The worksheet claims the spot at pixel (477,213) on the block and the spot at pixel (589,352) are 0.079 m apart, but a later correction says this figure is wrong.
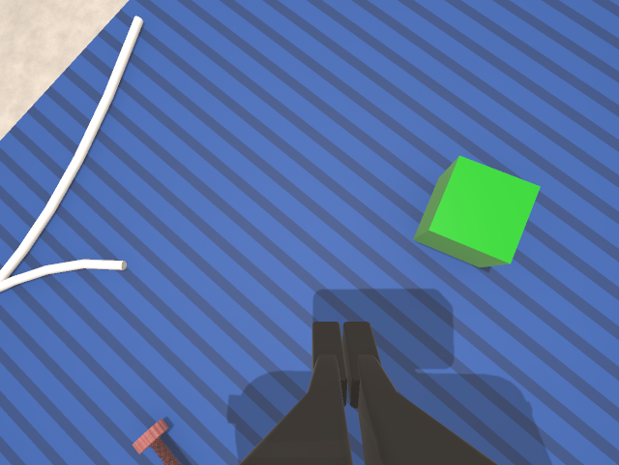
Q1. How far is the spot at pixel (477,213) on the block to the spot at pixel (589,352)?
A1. approximately 0.083 m

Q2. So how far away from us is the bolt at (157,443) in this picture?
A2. approximately 0.163 m

